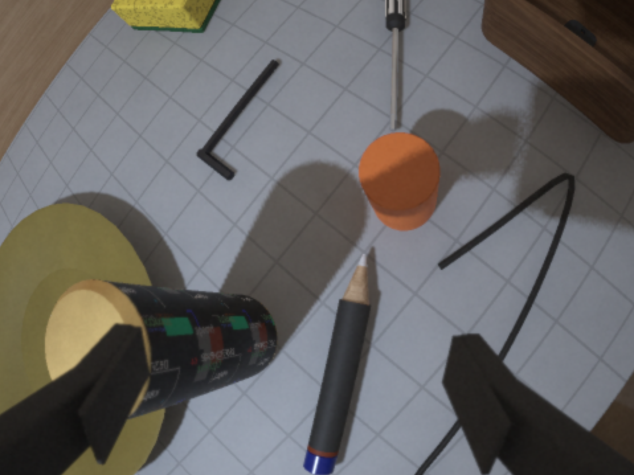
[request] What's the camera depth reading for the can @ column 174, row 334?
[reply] 5.6 in from the camera.
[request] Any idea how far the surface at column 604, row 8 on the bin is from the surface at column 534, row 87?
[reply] 3.9 in
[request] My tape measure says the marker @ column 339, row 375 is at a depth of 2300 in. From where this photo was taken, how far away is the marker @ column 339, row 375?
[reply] I think there's been a mix-up: it looks like 8.6 in, not 2300 in.
